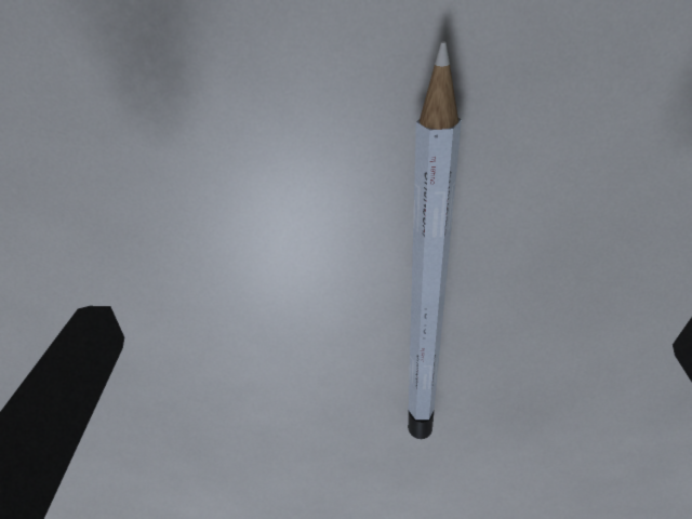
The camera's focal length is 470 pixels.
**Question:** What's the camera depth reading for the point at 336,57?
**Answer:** 9.4 cm

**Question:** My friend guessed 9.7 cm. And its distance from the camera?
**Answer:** 9.4 cm

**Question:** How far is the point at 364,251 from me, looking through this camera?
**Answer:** 12.7 cm

